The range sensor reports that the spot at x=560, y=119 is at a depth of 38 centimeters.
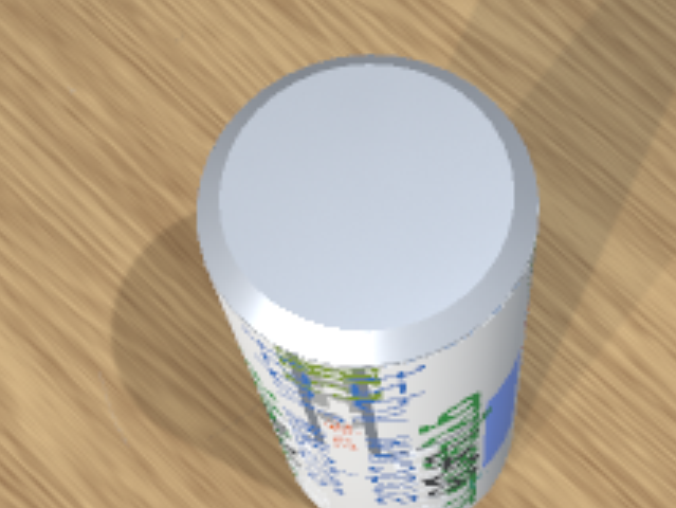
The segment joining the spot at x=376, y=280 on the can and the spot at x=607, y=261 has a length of 15.3 centimeters.
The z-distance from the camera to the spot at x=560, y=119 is 38 centimeters.
